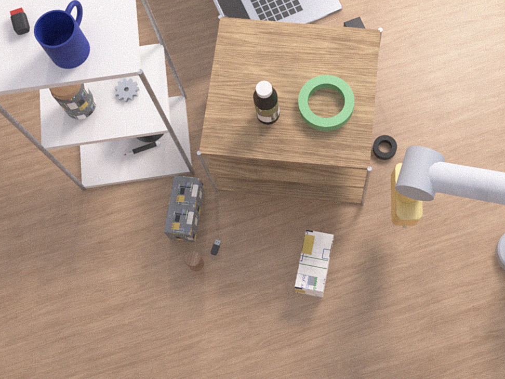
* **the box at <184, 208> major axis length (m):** 0.14
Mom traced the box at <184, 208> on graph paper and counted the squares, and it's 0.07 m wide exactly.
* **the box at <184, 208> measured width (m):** 0.07
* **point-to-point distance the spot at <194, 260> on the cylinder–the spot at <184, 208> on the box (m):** 0.11
